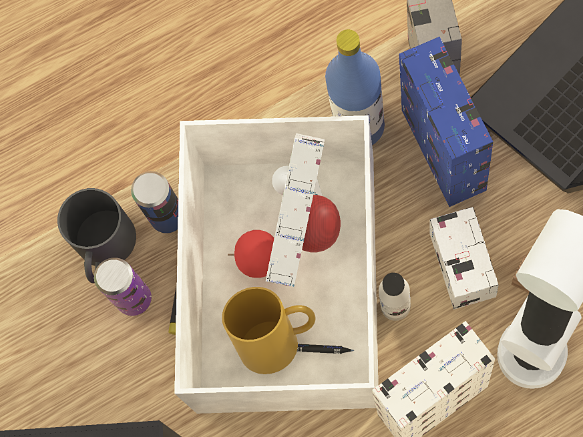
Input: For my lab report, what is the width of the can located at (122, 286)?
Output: About 0.05m across.
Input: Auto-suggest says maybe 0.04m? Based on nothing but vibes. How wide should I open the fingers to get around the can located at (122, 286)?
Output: Around 0.05m, I'd say.
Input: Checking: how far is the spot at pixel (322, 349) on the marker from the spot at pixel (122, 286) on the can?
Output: I get 0.3m.
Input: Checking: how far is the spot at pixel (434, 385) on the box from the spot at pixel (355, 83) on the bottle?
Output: Straight line: 0.42m.
